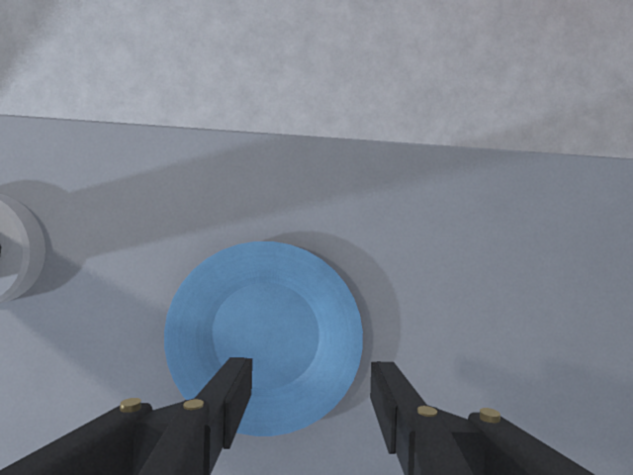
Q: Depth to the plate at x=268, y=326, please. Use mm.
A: 307 mm.
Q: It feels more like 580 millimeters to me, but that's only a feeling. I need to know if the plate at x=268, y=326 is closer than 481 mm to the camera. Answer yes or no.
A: Yes.
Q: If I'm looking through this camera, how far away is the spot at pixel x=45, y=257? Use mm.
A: 304 mm.
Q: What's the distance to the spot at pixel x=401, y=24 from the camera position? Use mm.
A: 1219 mm.
